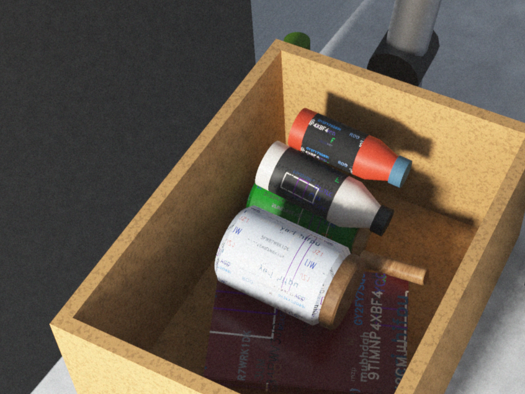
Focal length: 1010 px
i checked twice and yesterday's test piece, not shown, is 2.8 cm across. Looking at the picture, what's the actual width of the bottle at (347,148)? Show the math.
Depth ≈ 101.2 cm
Edges: (341, 169), (358, 130)
Apparent span = sqrt((358 - 341)^2 + (169 - 130)^2) = 43 px
True span = depth * apparent span / focal length = 101.2 * 43 / 1010 = 4.3 cm
